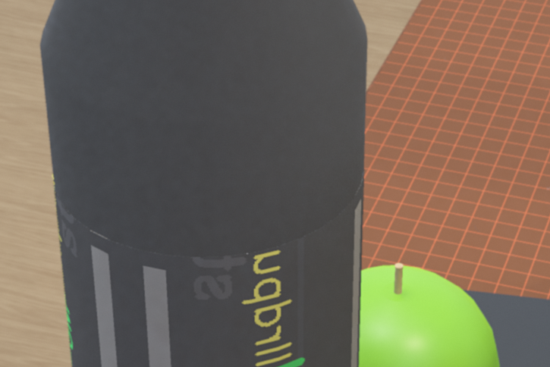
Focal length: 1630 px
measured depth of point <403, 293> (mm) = 500
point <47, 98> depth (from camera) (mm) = 374
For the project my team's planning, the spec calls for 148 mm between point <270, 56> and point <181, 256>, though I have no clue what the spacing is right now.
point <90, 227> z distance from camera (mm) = 376
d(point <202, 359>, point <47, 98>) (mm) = 71
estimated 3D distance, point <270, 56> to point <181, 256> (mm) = 52
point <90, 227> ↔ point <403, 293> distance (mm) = 151
